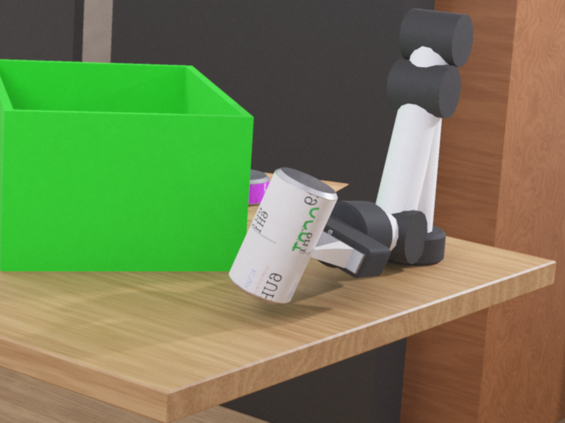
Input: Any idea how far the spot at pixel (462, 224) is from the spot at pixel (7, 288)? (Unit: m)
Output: 1.56 metres
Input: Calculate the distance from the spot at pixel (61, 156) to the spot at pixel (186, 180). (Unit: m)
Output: 0.13 metres
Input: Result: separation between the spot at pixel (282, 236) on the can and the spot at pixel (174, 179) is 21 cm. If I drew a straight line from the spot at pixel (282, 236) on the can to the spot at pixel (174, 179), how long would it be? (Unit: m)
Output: 0.21 metres
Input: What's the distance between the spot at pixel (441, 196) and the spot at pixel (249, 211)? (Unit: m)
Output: 1.11 metres
